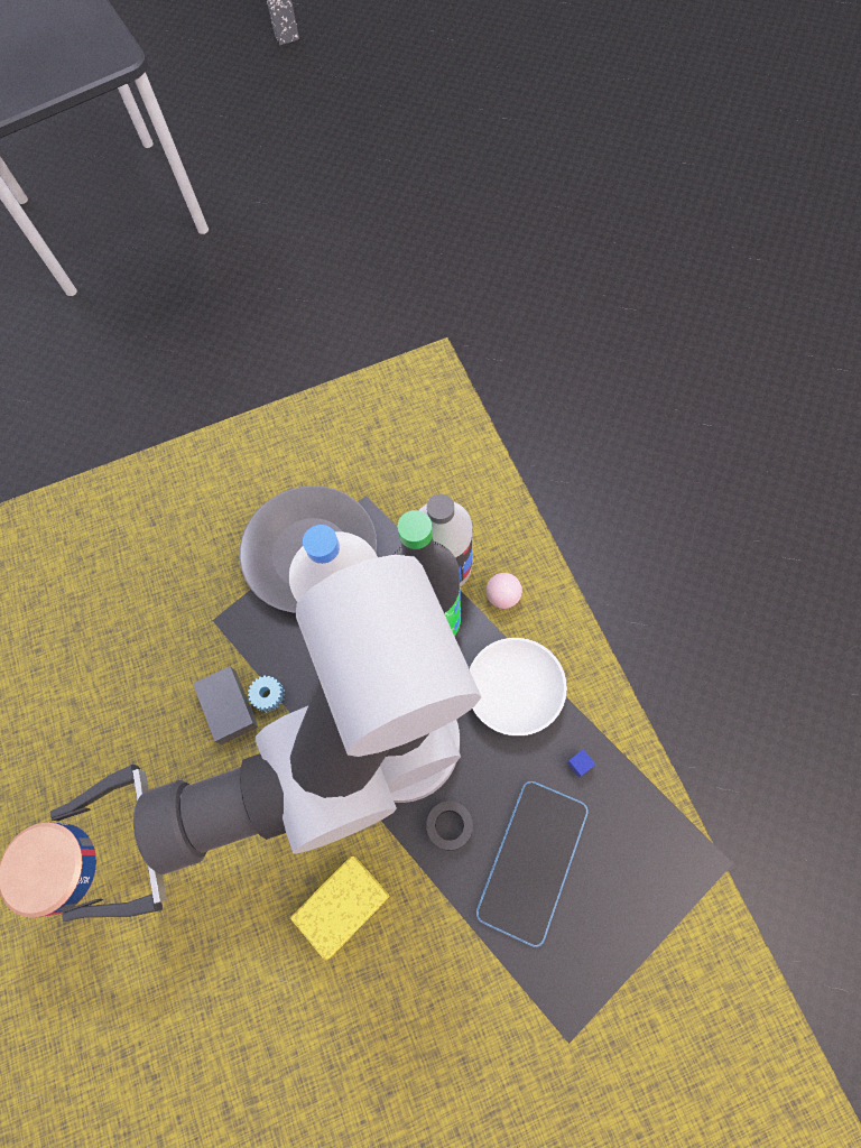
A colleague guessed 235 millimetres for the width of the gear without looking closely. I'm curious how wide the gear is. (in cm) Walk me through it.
Distance ≈ 91.2 cm
Edges: (254, 682), (279, 706)
Apparent size = sqrt((279 - 254)^2 + (706 - 682)^2) = 35 px
Focal length ≈ 770 px
Actual size = distance * apparent size / focal length = 91.2 * 35 / 770 = 4.1 cm
